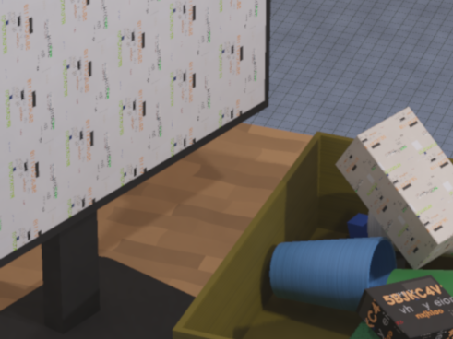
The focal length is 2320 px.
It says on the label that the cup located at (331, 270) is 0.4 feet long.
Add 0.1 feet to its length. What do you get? It works out to 0.5 feet.
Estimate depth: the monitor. 7.2 feet from the camera.
